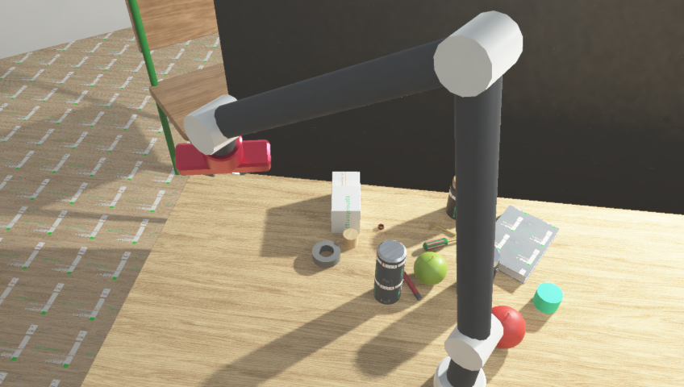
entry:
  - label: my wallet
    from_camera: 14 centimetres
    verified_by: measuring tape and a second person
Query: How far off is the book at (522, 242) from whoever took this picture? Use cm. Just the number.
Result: 110.5
